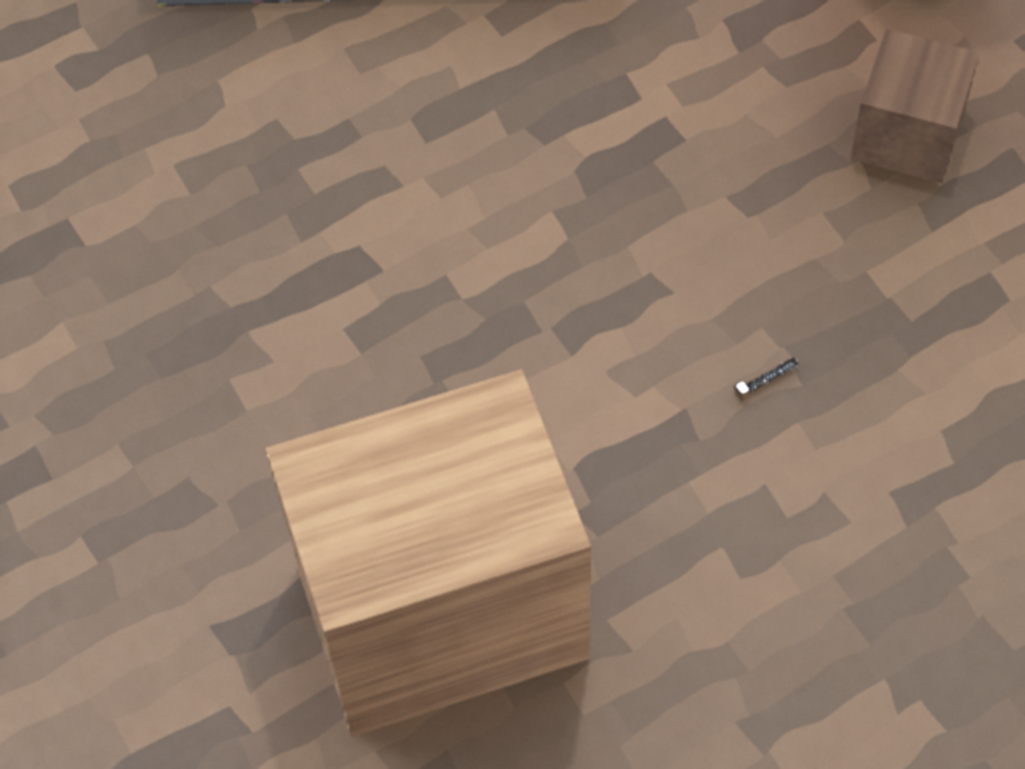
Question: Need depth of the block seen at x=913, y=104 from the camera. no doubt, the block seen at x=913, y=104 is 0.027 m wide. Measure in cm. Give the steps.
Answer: Real size ≈ 2.7 cm (from the question)
Edge pixels: (865, 92), (961, 118)
Size in pixels = √((961 - 865)² + (118 - 92)²) = 99 px
Focal length ≈ 2250 px
Depth = focal length · real size / size in pixels = 2250 · 2.7 / 99 = 61.4 cm
